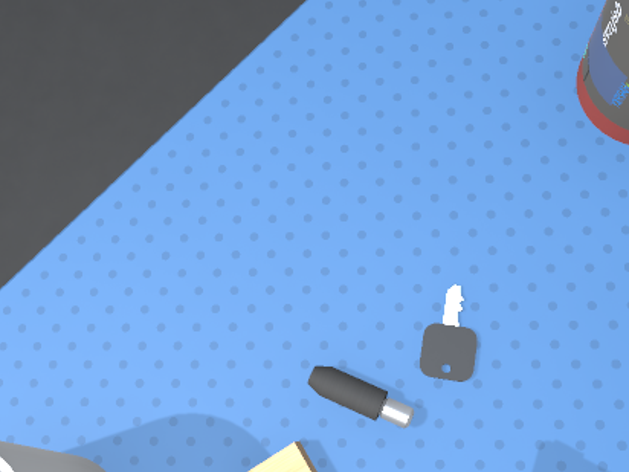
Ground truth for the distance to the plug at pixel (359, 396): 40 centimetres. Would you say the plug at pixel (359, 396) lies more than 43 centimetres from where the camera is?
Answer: no
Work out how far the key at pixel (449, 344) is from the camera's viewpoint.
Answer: Depth: 41 centimetres.
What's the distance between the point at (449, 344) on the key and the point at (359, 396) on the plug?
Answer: I get 6 centimetres.
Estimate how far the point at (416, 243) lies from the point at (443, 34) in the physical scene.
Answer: It comes to 14 centimetres.
